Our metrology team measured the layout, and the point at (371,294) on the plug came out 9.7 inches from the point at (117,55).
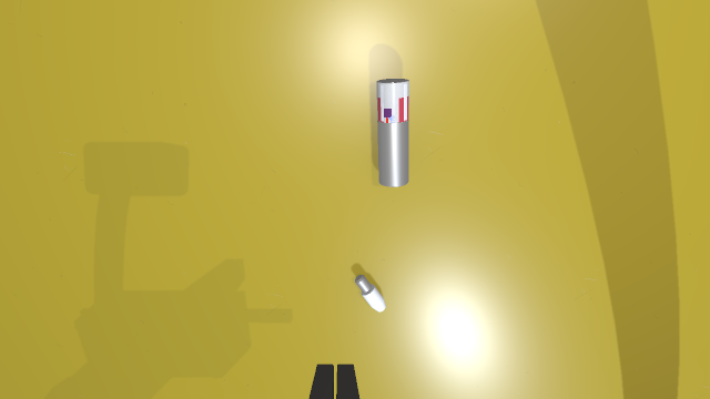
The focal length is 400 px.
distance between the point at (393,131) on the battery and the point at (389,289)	5.6 inches
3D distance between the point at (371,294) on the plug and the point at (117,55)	9.7 inches
